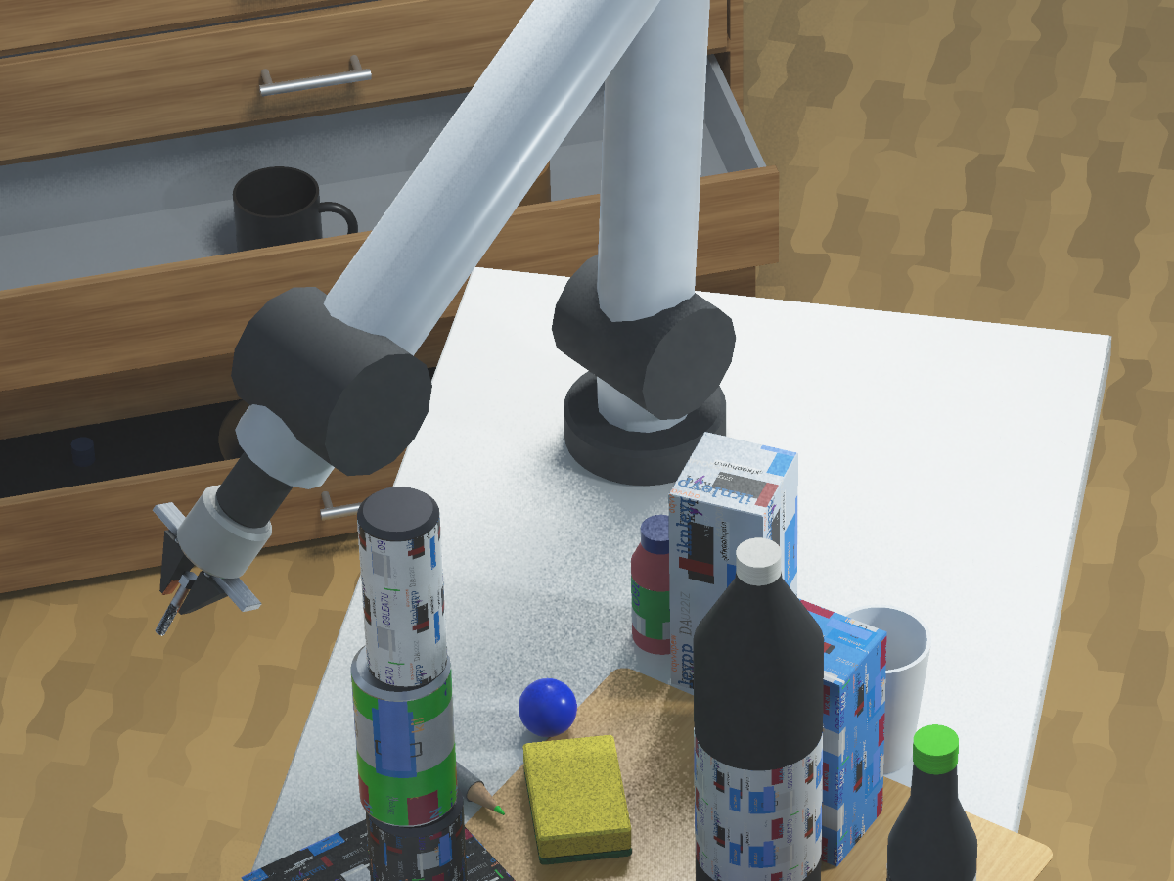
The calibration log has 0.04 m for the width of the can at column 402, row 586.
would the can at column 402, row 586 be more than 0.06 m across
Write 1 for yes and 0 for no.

0

